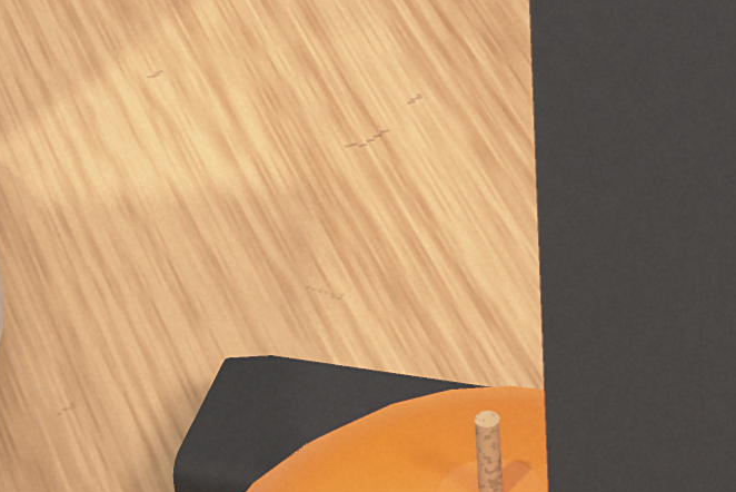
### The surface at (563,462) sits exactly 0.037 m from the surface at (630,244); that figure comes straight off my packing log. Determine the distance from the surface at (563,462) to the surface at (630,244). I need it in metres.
0.037

